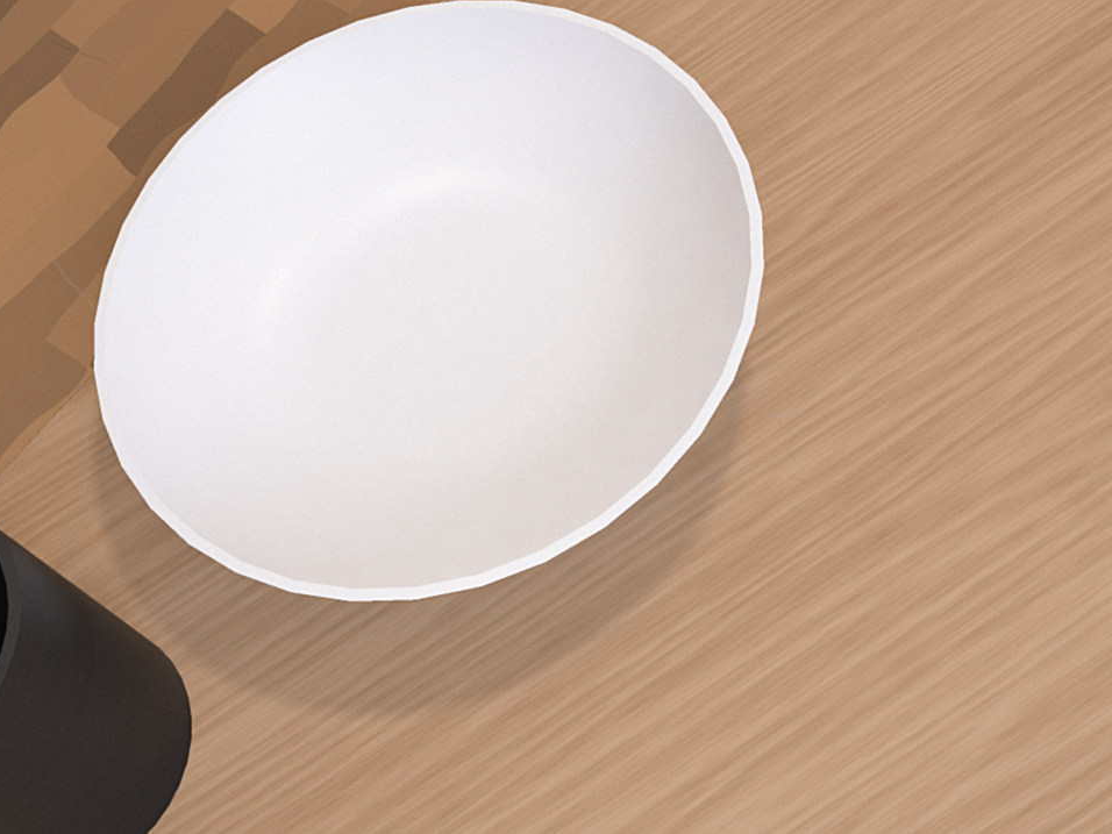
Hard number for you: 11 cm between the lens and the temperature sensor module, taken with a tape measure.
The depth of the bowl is 45 cm.
